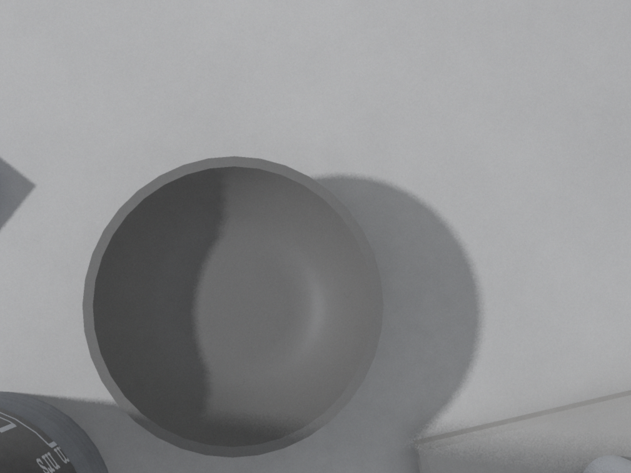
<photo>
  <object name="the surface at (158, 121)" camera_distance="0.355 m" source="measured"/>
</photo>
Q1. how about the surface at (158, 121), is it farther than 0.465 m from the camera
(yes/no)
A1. no

